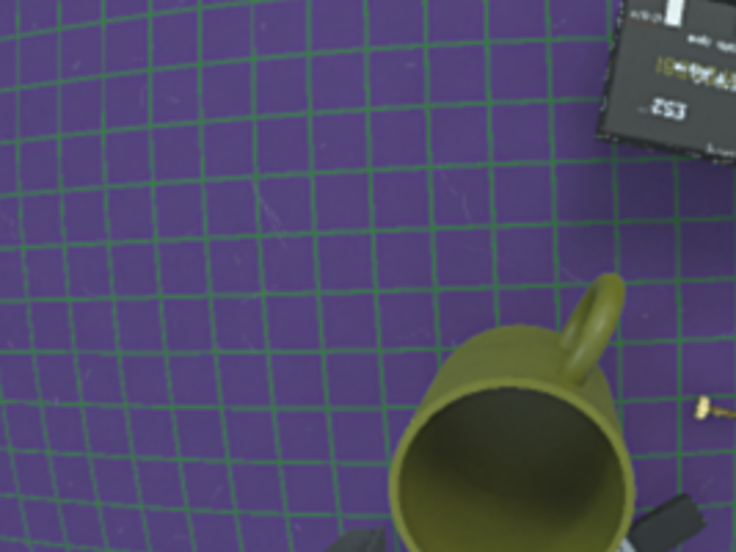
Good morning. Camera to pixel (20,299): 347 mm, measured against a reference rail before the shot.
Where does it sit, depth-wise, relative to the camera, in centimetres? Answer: It's 34.7cm away.
